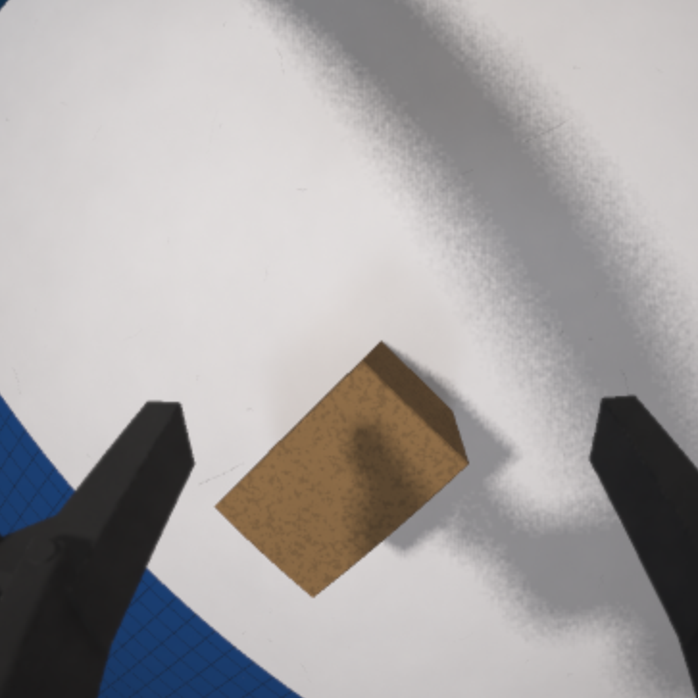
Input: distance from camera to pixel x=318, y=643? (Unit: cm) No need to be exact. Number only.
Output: 31
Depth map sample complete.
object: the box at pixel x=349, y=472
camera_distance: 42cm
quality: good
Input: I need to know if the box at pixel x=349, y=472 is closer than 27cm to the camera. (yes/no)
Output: No
